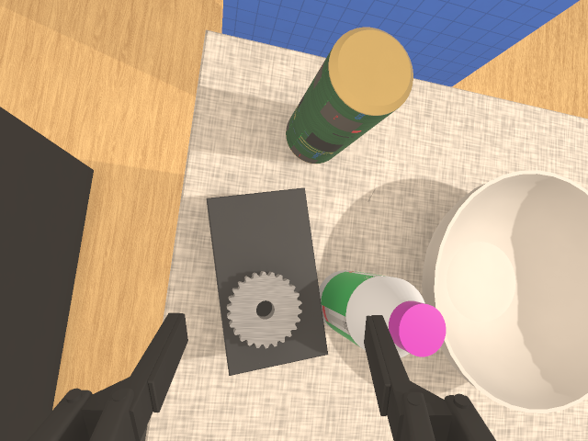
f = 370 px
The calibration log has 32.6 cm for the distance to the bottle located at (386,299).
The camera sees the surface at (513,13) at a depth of 92.1 cm.
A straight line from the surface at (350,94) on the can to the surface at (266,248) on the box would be 16.7 cm long.
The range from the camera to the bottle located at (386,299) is 32.6 cm.
